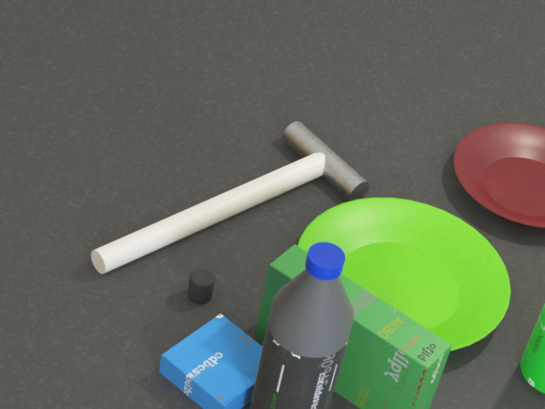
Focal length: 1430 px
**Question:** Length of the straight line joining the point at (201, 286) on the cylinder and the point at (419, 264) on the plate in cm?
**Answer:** 23.4 cm.

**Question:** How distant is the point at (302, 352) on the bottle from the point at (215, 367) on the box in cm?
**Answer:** 13.7 cm.

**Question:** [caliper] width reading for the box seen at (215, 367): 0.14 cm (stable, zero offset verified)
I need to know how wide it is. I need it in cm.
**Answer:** It looks closer to 8.1 cm, so I'd double-check that 0.14 cm.

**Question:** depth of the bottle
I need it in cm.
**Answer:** 116.3 cm.

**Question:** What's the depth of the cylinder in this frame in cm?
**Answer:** 134.8 cm.

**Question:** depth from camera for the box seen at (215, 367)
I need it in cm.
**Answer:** 128.2 cm.

